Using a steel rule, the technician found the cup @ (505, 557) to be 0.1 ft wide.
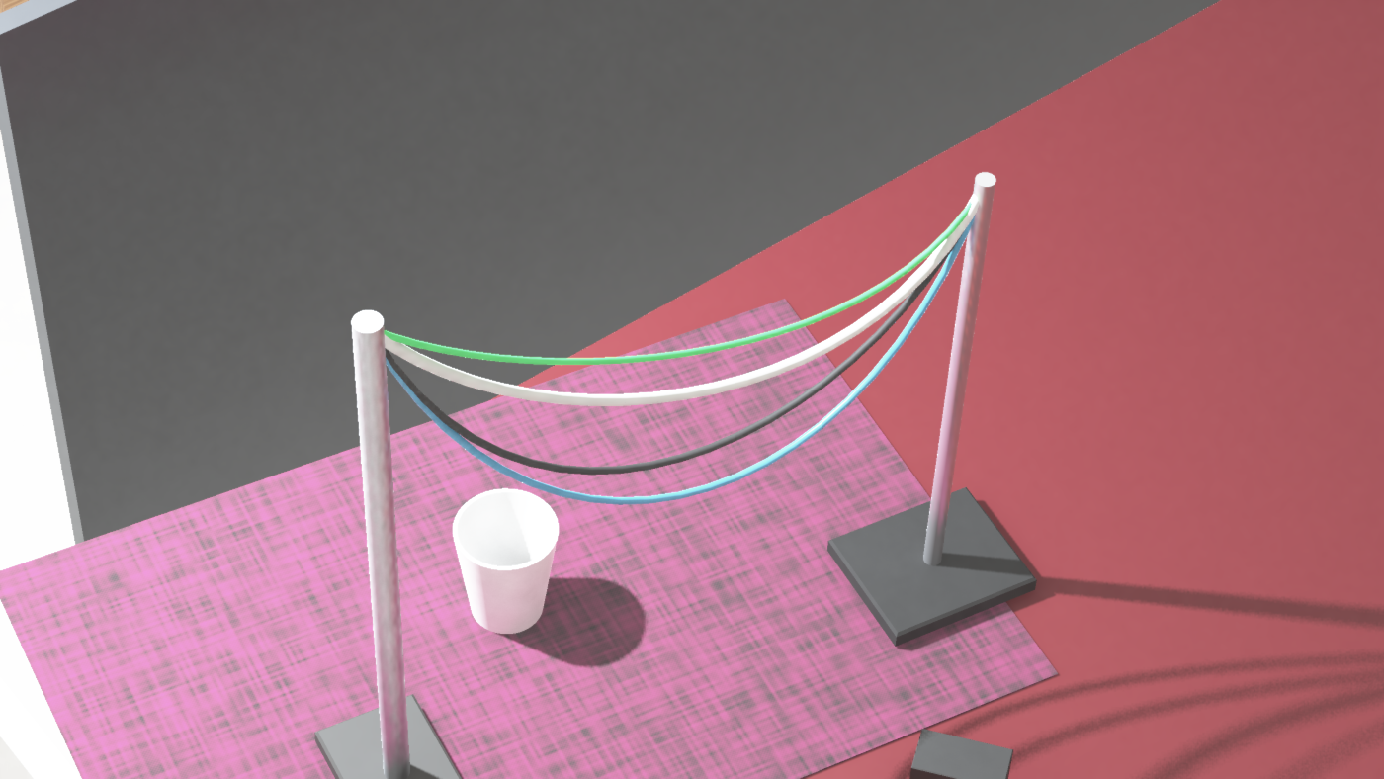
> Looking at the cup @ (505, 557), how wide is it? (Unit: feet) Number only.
0.1
